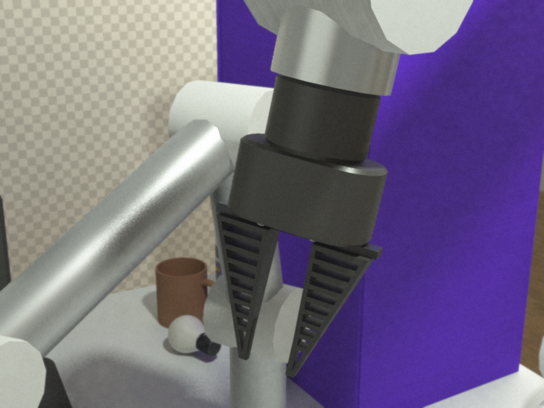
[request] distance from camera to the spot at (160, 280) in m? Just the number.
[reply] 1.18
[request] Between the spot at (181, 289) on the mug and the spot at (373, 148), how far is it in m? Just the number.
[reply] 0.447
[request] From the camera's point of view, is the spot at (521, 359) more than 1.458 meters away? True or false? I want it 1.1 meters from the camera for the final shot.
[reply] True
